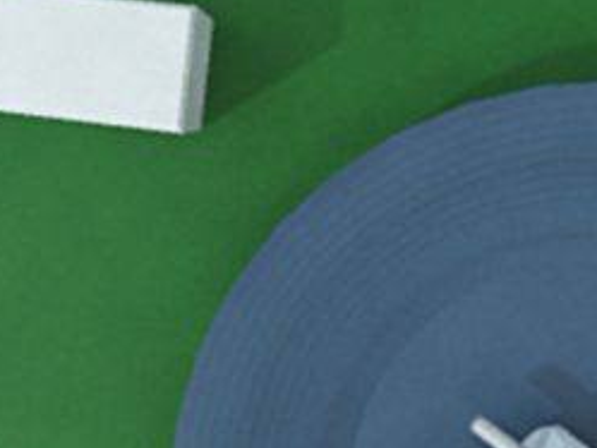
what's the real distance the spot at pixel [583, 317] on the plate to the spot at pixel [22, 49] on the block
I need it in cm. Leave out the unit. 14.4
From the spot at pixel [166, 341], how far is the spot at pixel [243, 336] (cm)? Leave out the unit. 2.6
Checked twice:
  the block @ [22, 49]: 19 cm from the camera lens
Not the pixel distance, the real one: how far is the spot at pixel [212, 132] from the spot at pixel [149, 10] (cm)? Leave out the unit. 4.3
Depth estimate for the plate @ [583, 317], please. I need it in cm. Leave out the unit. 22
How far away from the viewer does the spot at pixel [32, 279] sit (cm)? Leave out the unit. 22.8
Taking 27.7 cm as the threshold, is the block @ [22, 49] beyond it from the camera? No.
